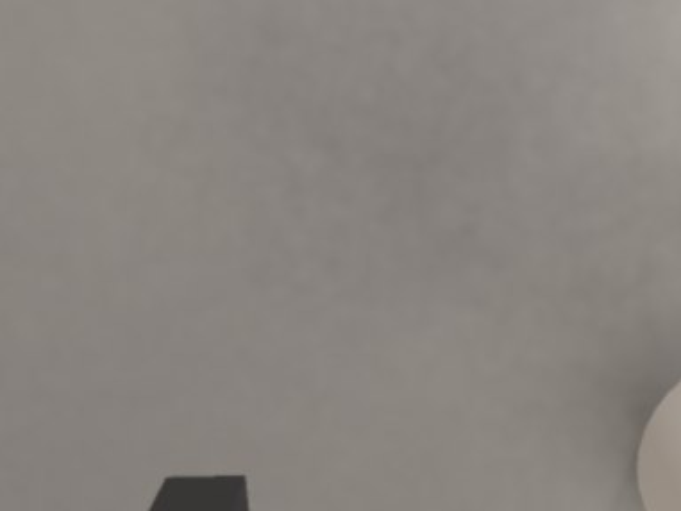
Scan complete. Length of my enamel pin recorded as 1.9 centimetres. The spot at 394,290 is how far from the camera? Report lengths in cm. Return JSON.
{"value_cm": 20.7}

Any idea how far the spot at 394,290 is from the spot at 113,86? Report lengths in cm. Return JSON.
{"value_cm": 7.8}

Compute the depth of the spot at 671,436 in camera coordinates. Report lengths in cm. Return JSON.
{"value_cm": 19.9}

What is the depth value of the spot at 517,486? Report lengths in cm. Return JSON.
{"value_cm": 22.2}

